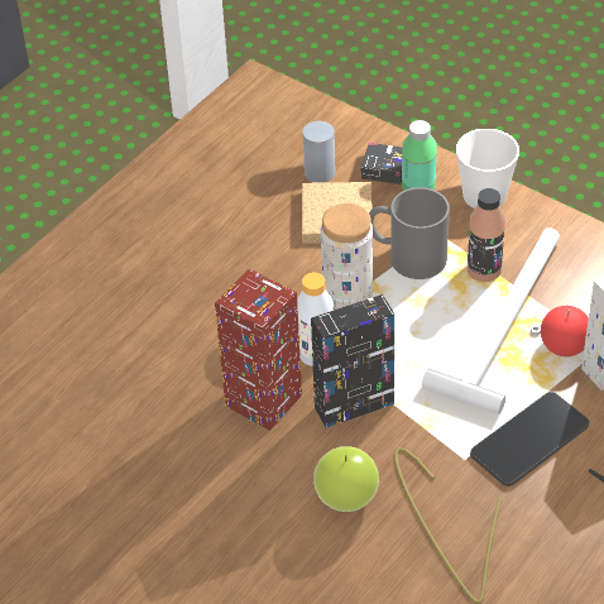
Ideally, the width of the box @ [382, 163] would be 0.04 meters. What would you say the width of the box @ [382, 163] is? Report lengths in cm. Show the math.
Depth ≈ 253.7 cm
Endpoints: (363, 160), (401, 165)
Size in pixels = √((401 - 363)² + (165 - 160)²) = 38 px
Focal length ≈ 1710 px
Real size = depth · size in pixels / focal length = 253.7 · 38 / 1710 = 5.6 cm
